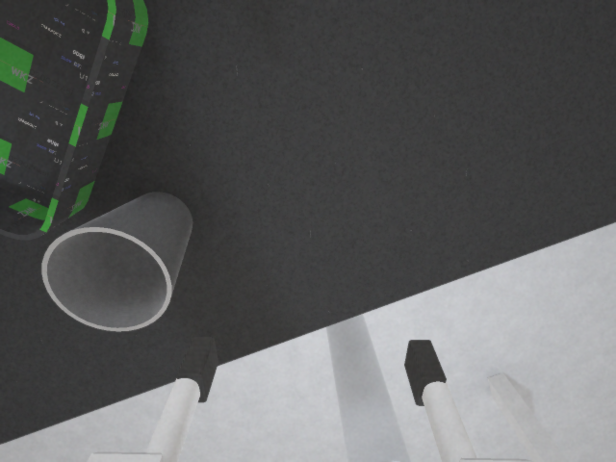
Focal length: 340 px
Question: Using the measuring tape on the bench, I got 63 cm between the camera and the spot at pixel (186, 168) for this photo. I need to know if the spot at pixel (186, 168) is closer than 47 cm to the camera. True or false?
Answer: false

